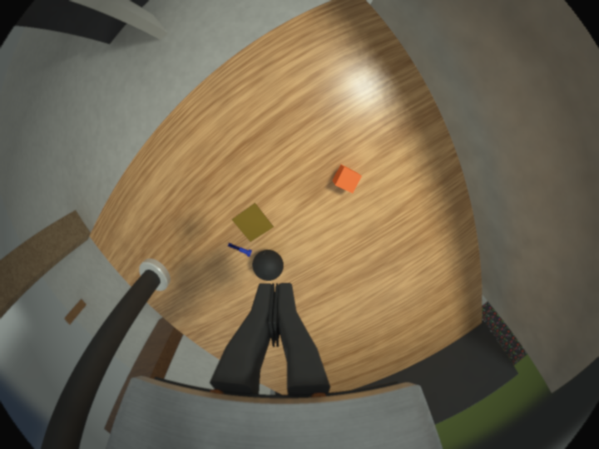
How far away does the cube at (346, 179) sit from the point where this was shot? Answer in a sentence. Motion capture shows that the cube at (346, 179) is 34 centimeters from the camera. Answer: That's 34 centimeters.
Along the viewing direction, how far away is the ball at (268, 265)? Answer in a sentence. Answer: That's 38 centimeters.
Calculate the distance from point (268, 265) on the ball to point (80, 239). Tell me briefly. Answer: Straight line: 211 centimeters.
